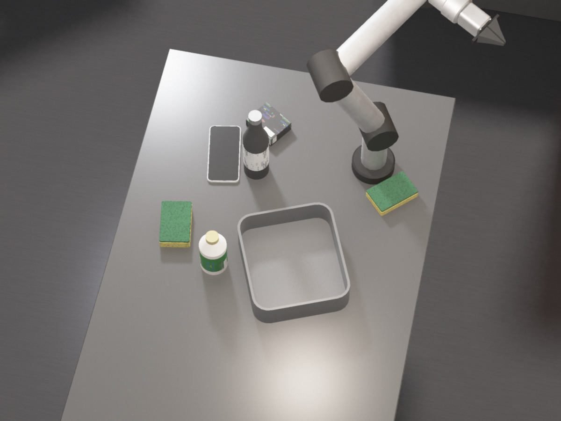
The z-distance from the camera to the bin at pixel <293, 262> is 398 centimeters.
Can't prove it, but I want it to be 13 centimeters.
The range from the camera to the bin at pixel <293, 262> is 398 centimeters.
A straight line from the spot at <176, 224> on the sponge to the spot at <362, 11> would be 157 centimeters long.
